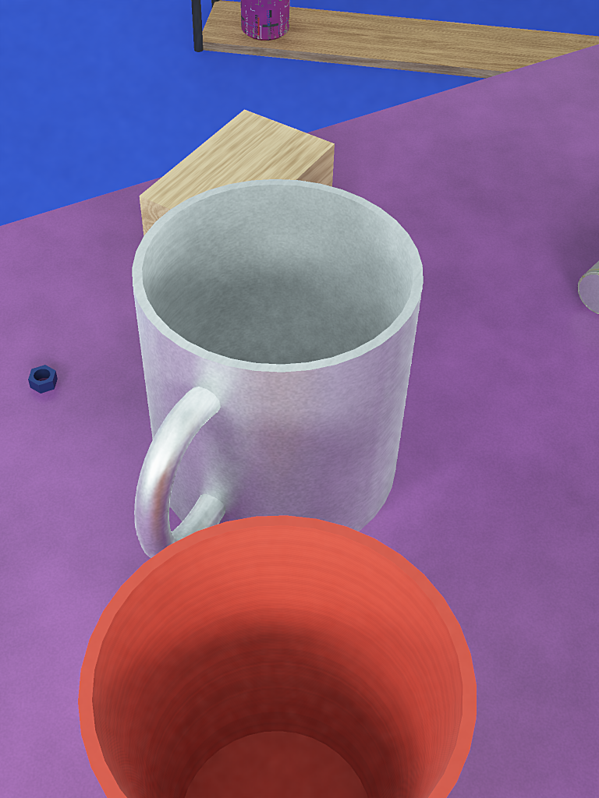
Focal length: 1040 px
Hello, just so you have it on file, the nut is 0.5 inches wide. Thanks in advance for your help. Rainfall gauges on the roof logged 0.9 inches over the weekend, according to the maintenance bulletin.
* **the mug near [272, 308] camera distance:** 17.8 inches
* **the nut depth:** 18.8 inches
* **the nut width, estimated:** 0.5 inches
